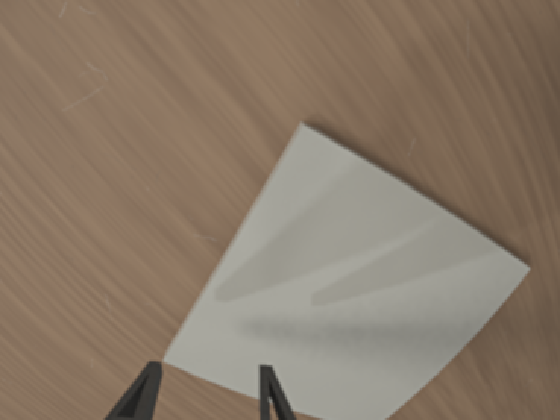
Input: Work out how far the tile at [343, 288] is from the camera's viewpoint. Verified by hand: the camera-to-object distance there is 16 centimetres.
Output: Seen from the camera, the tile at [343, 288] lies at a depth of 16 centimetres.
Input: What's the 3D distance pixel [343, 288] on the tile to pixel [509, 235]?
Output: The straight-line distance between pixel [343, 288] on the tile and pixel [509, 235] is 8.6 centimetres.
